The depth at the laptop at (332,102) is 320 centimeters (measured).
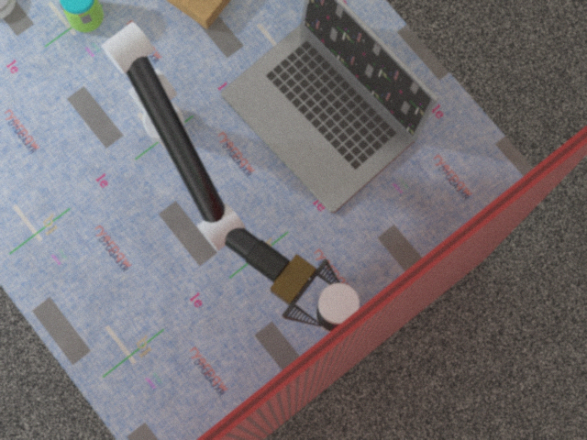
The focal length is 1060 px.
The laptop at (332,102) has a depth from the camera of 320 centimeters.
